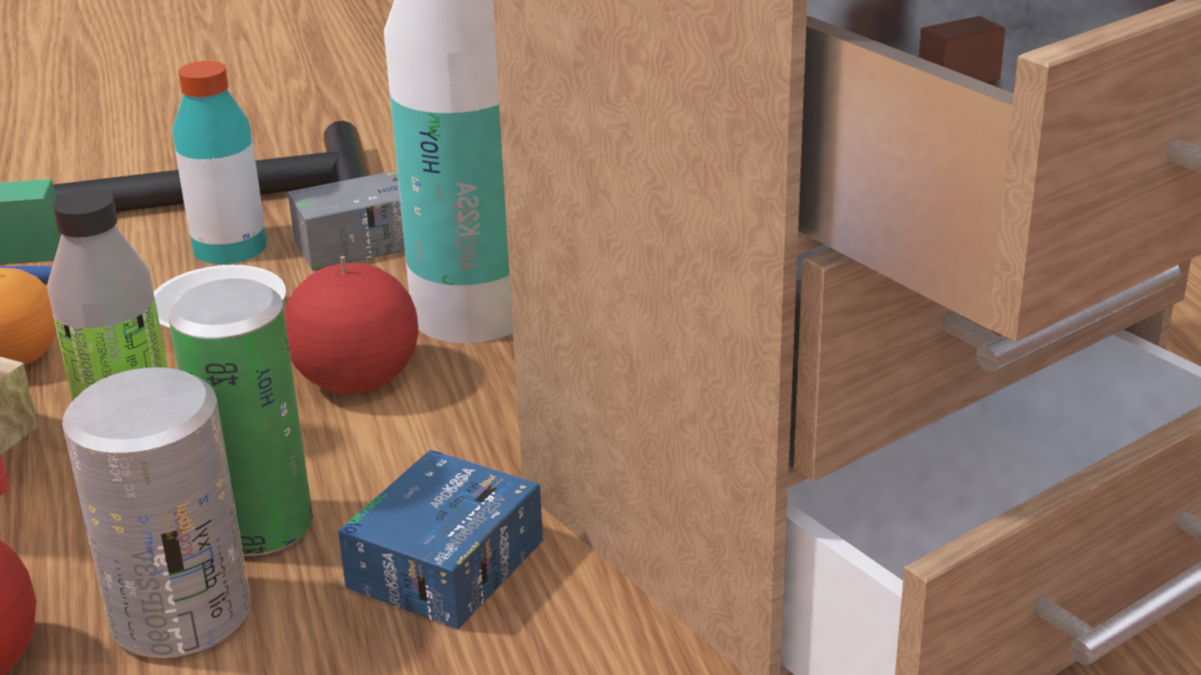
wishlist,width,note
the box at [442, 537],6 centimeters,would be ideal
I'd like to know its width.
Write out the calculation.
Distance from the camera ~ 79.8 cm
Edges: (365, 507), (519, 564)
Apparent size = sqrt((519 - 365)**2 + (564 - 507)**2) = 164 px
Focal length ~ 1650 px
Actual size = distance from the camera * apparent size / focal length = 79.8 * 164 / 1650 = 7.9 cm
